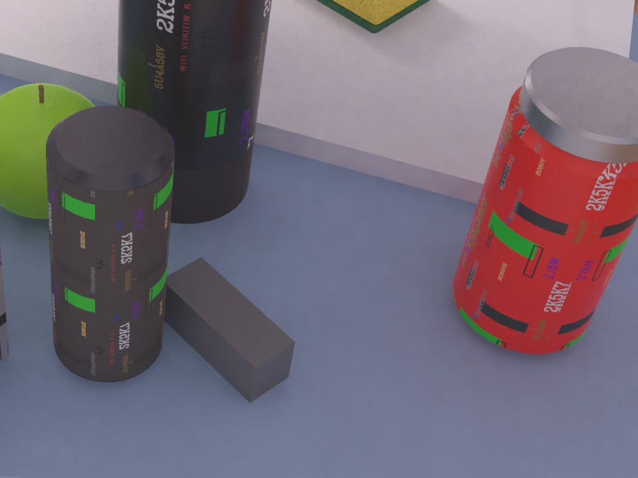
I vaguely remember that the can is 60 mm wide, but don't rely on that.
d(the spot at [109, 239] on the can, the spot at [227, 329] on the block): 94 mm.
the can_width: 51 mm.
